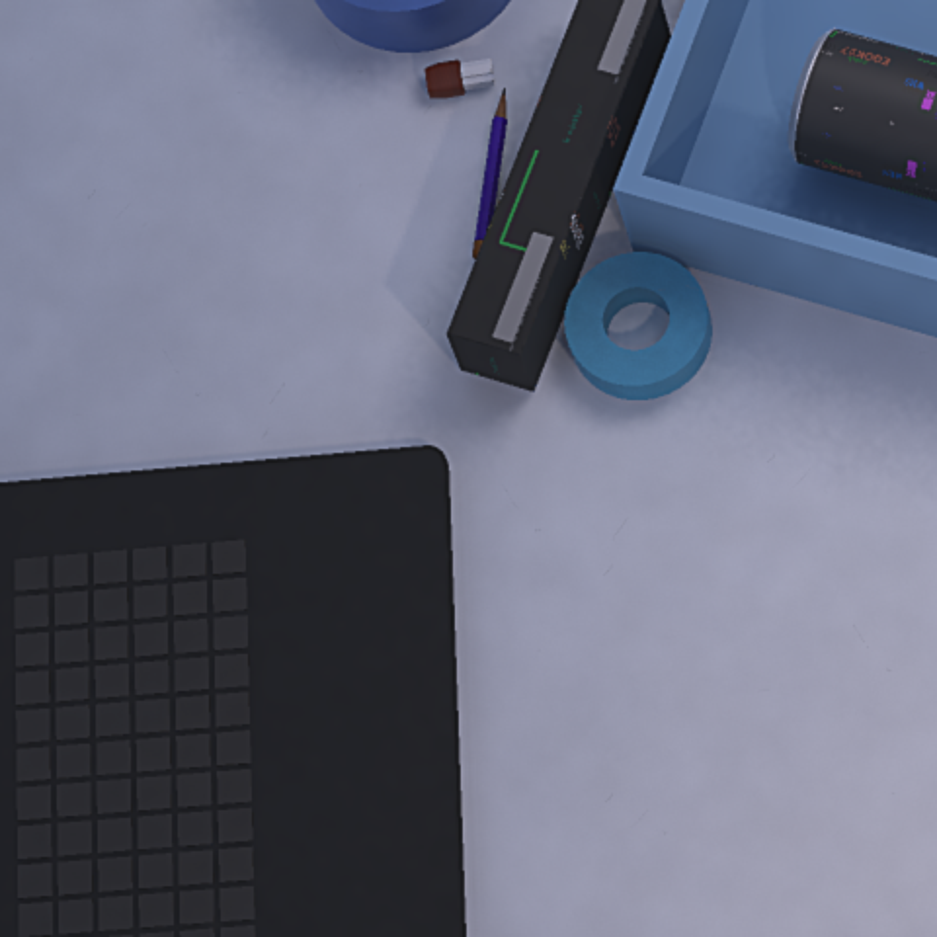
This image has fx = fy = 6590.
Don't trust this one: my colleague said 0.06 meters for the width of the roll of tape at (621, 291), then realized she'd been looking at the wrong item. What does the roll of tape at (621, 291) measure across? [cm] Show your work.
Depth ≈ 310.5 cm
Opposite edges: (570, 348), (705, 303)
Span in the image = sqrt((705 - 570)^2 + (348 - 303)^2) = 142 px
True span = depth * span in the image / focal length = 310.5 * 142 / 6590 = 6.7 cm
